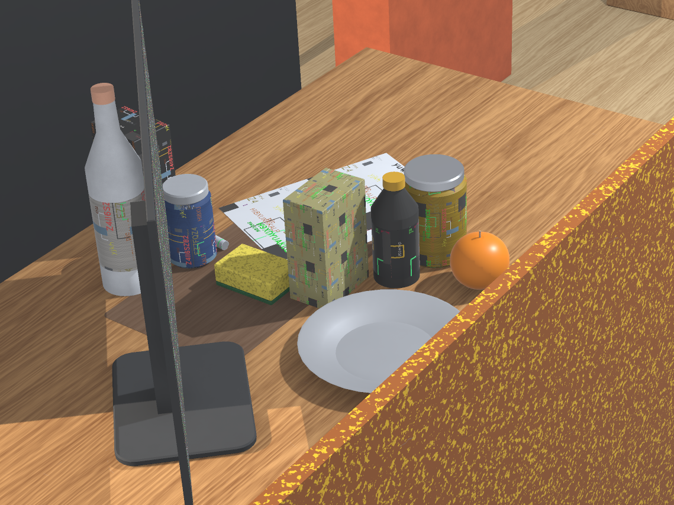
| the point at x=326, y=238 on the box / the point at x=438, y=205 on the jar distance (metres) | 0.17 |
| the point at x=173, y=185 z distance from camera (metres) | 2.11 |
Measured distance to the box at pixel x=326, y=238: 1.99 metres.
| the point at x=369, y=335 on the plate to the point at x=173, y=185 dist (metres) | 0.36 |
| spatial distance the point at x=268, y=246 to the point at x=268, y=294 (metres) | 0.15 |
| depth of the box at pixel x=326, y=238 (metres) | 1.99 |
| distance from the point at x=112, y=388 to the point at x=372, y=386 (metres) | 0.33 |
